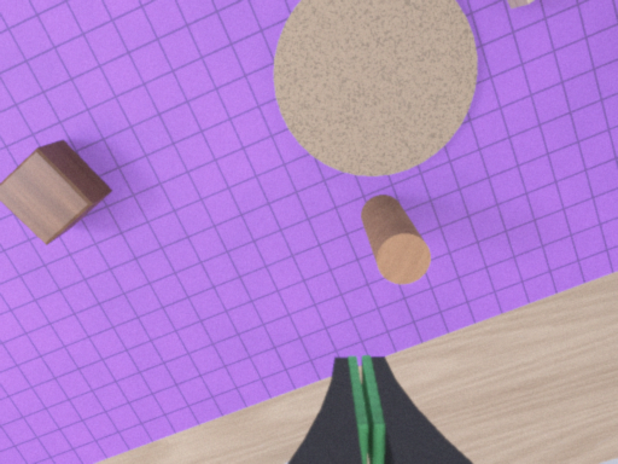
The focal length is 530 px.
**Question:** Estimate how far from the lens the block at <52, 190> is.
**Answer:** 24.1 cm from the camera.

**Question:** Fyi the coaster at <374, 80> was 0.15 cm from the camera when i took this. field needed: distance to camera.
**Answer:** I think there's been a mix-up: it looks like 25.1 cm, not 0.15 cm.

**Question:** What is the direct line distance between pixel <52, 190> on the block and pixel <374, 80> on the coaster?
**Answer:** Roughly 15.7 cm in a straight line.

